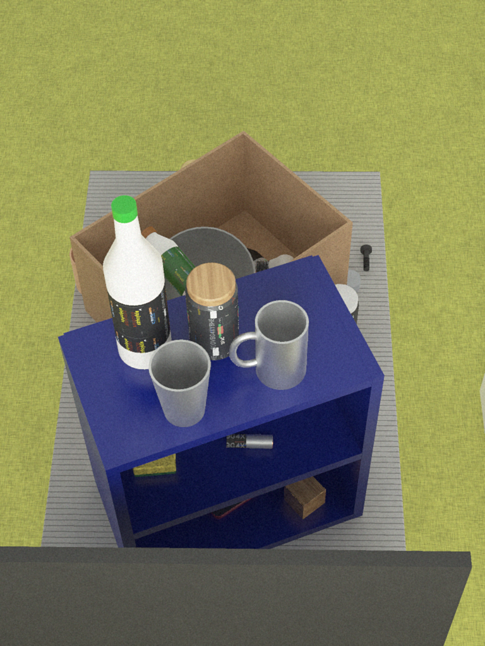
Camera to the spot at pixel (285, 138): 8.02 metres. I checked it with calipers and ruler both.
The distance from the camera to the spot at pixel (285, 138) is 8.02 metres.
